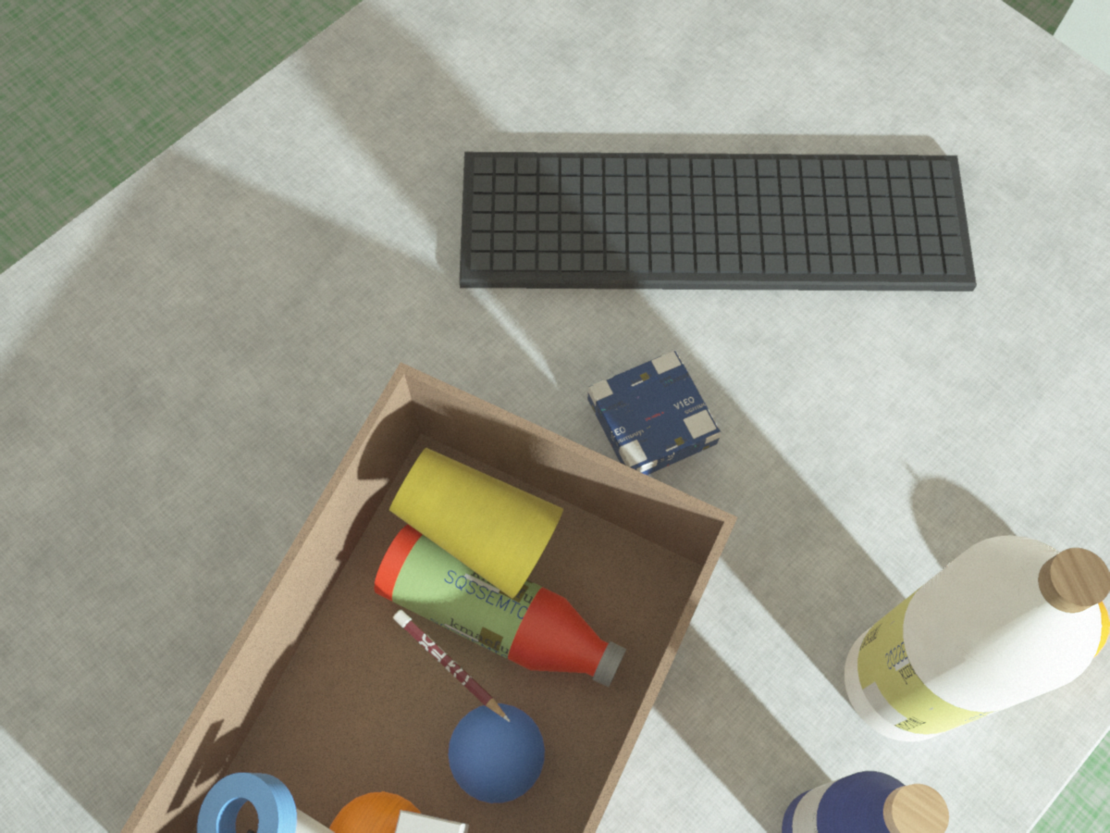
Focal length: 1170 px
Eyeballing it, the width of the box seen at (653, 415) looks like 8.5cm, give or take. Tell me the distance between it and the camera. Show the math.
Real span: about 8.2 cm
Opposite edges: (606, 435), (700, 394)
Apparent span = sqrt((700 - 606)^2 + (435 - 394)^2) = 103 px
Distance = focal length * real span / apparent span = 1170 * 8.2 / 103 = 93.1 cm
